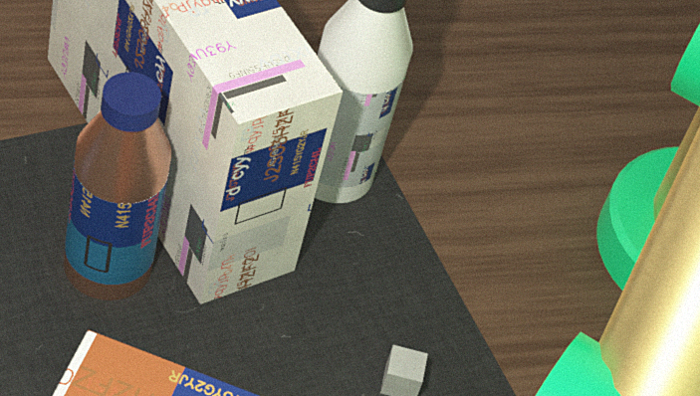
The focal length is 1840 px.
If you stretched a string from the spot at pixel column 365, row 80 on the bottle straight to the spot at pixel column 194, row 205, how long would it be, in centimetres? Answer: 12 centimeters.
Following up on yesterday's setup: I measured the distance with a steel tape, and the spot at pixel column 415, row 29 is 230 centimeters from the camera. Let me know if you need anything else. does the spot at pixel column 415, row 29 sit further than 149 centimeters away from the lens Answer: Yes.
